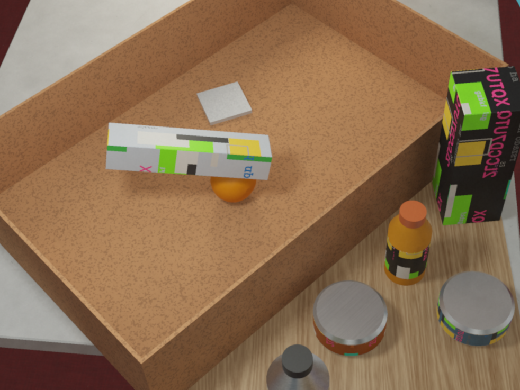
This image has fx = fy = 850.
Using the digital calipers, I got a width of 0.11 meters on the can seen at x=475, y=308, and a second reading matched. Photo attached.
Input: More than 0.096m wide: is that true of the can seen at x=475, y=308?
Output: Yes.
